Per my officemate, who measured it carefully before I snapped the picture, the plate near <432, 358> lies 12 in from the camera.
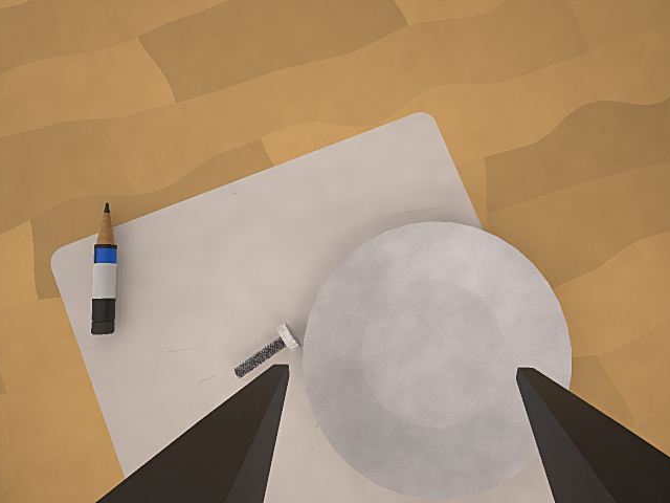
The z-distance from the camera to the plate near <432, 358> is 12 in.
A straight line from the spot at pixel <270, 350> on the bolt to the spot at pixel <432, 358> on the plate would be 4.7 in long.
